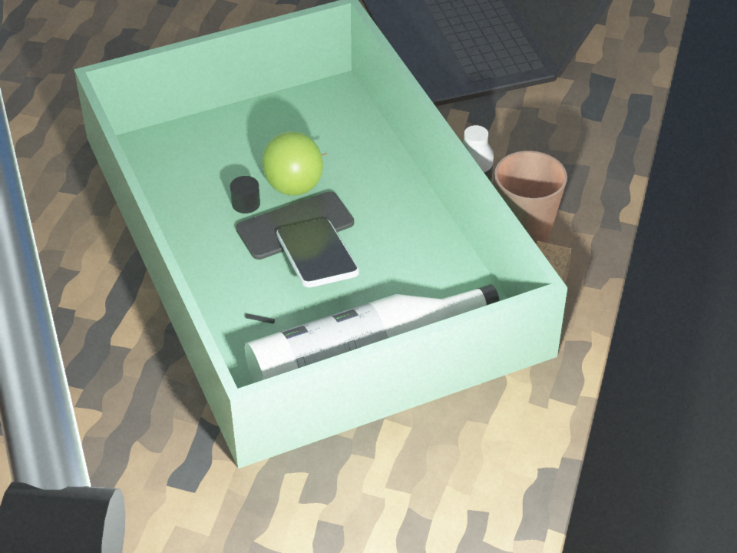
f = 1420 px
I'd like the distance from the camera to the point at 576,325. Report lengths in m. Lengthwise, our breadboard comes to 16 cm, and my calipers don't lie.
The point at 576,325 sits about 1.72 m away.
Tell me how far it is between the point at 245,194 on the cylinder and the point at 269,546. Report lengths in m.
About 0.51 m, straight-line.
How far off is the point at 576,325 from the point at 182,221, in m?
That's roughly 0.52 m.
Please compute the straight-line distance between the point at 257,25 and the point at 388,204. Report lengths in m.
~0.31 m
